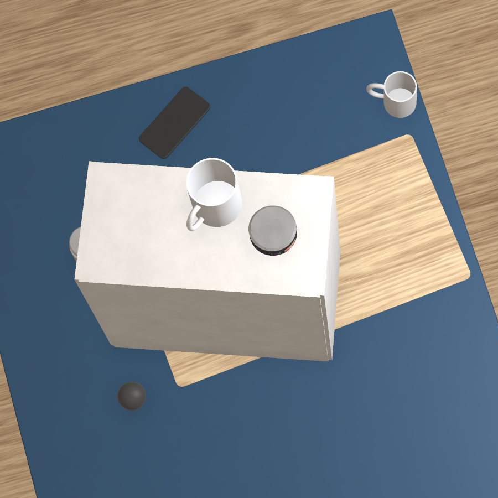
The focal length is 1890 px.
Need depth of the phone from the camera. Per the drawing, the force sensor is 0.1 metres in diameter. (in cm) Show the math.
Physical size: about 15.3 cm
Opposite edges: (150, 149), (198, 95)
Apparent size = sqrt((198 - 150)^2 + (149 - 95)^2) = 72 px
Depth = focal length * physical size / apparent size = 1890 * 15.3 / 72 = 401.6 cm
